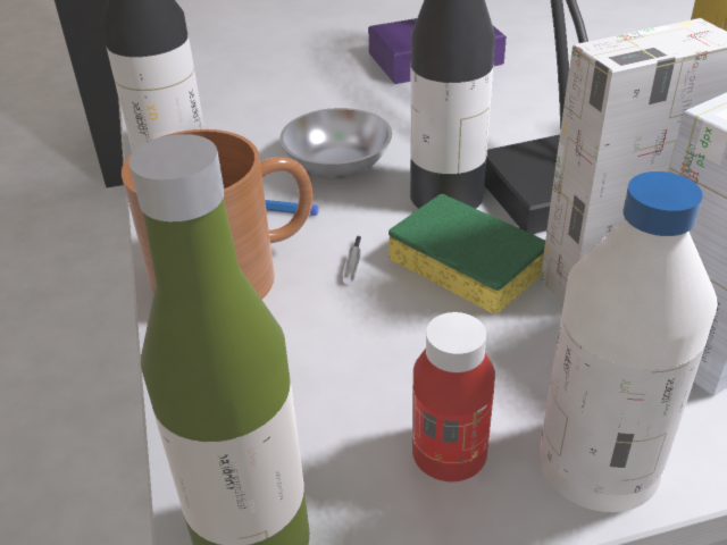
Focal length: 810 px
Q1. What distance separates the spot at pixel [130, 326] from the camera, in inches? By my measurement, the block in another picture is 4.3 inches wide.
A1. 62.5 inches from the camera.

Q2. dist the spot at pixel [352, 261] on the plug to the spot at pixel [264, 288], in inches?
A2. Around 2.7 inches.

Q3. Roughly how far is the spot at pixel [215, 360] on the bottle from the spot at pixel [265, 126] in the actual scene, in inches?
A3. Approximately 19.3 inches.

